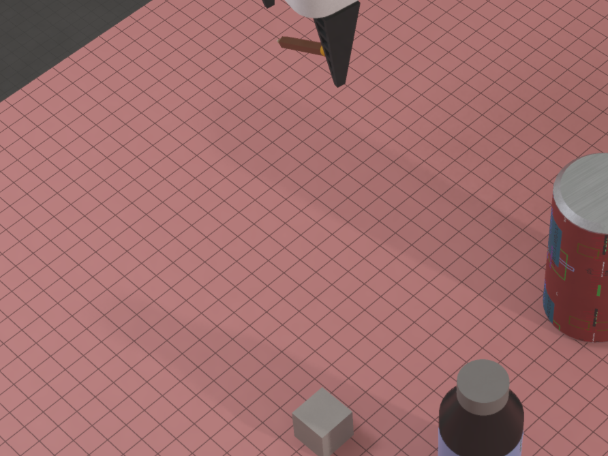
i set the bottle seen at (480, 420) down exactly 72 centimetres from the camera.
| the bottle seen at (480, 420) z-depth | 72 centimetres |
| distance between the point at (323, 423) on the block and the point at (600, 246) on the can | 15 centimetres |
